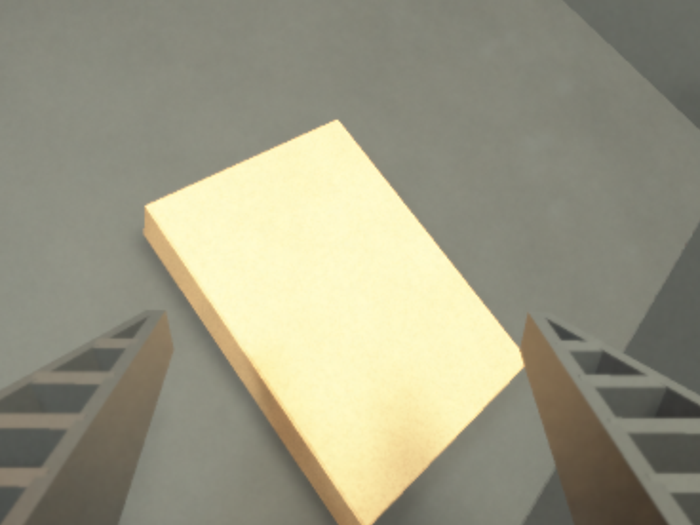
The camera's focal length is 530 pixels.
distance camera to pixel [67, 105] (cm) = 18.8
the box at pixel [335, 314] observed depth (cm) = 17
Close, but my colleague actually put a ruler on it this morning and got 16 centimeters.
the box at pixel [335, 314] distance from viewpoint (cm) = 16
